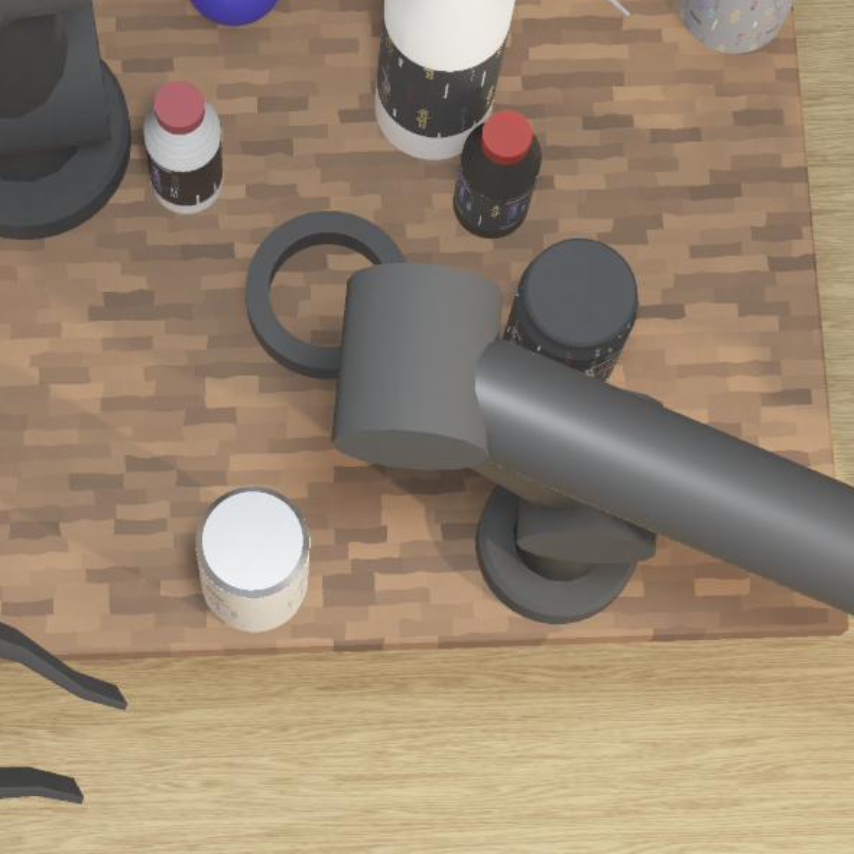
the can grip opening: 0.06 m
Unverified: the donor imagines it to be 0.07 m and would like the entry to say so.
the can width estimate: 0.06 m
